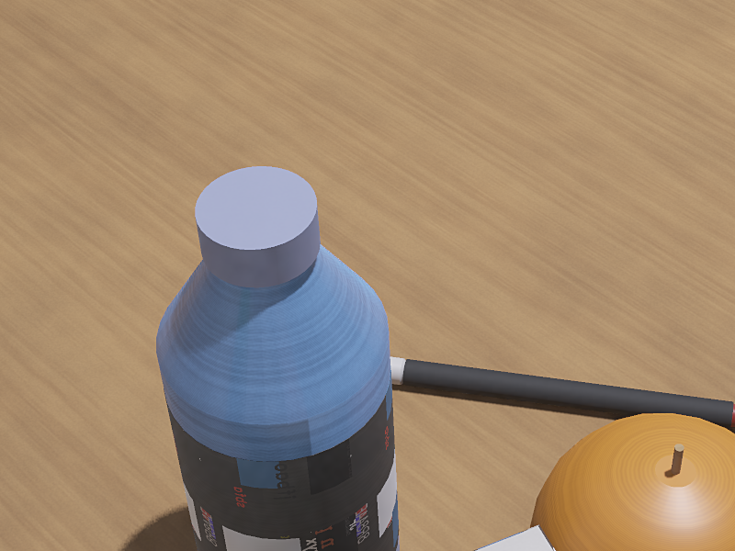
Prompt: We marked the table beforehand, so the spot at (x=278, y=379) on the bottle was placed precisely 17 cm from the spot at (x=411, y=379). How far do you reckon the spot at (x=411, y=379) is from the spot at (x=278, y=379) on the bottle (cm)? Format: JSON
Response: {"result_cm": 17}

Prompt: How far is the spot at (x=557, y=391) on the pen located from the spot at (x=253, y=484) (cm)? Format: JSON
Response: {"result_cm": 16.9}

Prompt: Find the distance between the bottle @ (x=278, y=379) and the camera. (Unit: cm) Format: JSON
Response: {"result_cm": 45.2}

